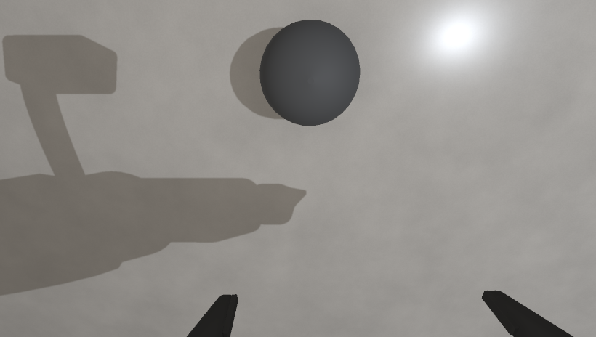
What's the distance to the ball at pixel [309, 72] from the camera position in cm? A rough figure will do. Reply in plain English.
The scene depth at the ball at pixel [309, 72] is 13 cm.
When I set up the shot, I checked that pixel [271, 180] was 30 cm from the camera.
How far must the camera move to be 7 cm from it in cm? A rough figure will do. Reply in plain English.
It works out to 23 cm.
